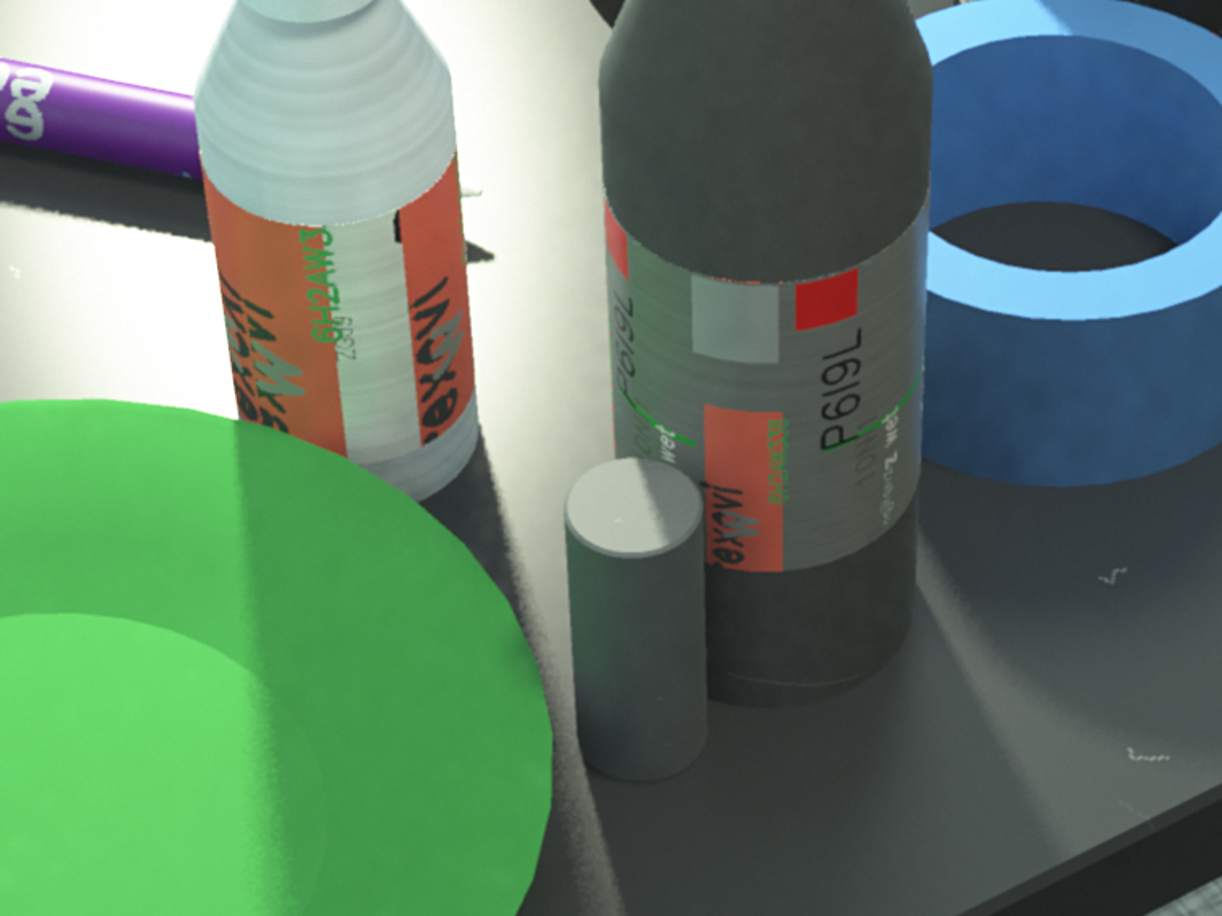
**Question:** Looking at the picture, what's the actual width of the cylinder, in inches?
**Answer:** About 1 inch across.

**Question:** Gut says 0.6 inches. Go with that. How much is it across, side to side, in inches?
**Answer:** Roughly 1 inch.

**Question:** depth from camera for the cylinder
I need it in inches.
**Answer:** I'd estimate 29.4 inches.

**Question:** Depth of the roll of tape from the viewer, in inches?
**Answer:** Looks like 34.8 inches.

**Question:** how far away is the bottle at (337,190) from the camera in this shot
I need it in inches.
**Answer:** It's 30.2 inches away.

